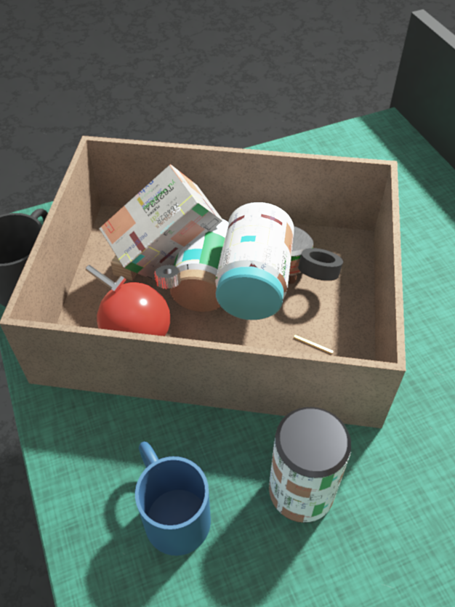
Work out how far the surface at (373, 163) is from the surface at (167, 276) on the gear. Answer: 291mm.
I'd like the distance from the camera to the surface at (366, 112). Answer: 2136mm.
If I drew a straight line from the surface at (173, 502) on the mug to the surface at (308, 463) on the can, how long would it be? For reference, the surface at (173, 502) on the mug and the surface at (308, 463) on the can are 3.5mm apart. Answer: It looks closer to 171mm, so I'd double-check that 3.5mm.
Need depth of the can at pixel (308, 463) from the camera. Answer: 539mm.
